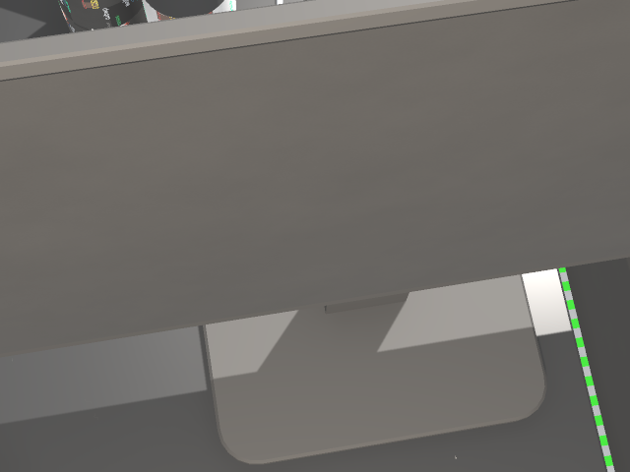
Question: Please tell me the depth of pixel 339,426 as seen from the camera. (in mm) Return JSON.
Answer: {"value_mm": 689}

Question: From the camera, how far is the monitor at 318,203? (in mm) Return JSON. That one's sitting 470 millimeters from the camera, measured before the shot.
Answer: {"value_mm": 470}

